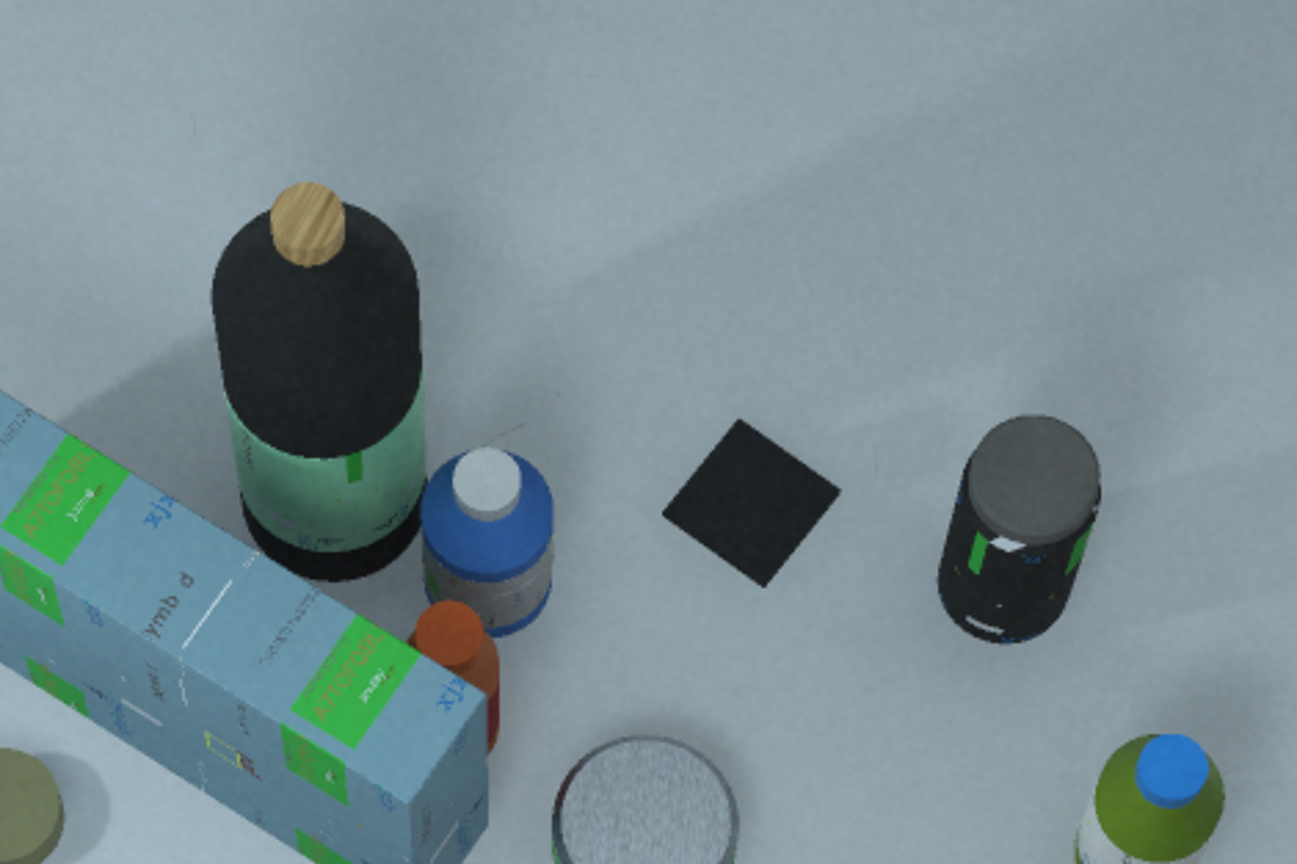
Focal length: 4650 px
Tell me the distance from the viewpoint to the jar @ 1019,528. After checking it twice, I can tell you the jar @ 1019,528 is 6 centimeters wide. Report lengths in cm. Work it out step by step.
Real span ≈ 6.0 cm (given)
Edges: (952, 512), (1083, 546)
Span in the image = √((1083 − 952)² + (546 − 512)²) = 135 px
Distance = focal length × real span ÷ span in the image = 4650 × 6.0 ÷ 135 = 206.7 cm
